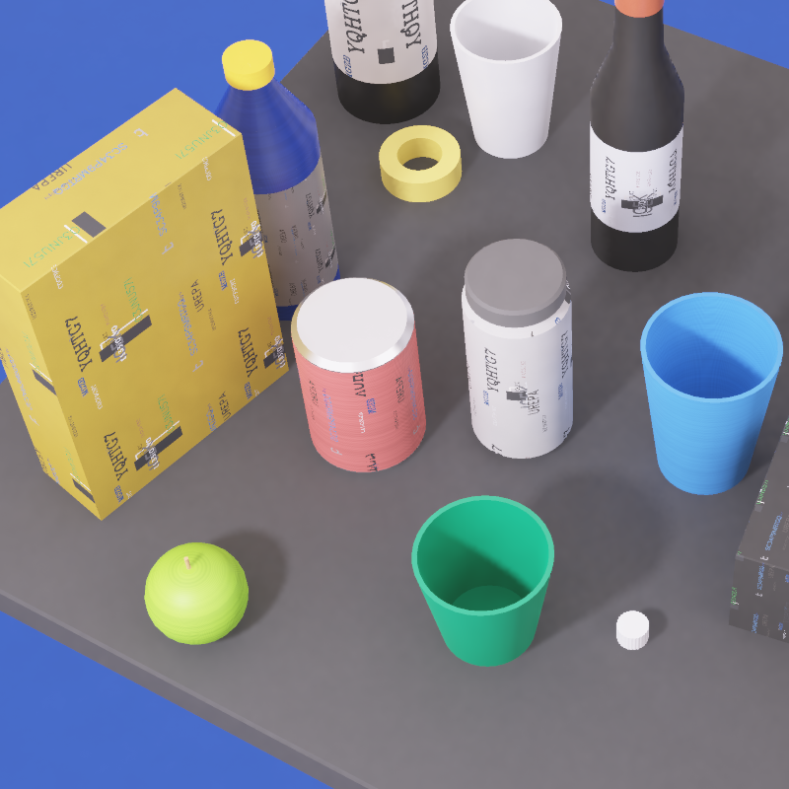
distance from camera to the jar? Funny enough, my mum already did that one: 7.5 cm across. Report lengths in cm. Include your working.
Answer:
Real size: about 7.5 cm (your figure)
Edge pixels: (465, 350), (571, 346)
Size in the image = sqrt((571 - 465)^2 + (350 - 346)^2) = 106 px
Focal length: about 1970 px
Distance = focal length * real size / size in the image = 1970 * 7.5 / 106 = 139.4 cm
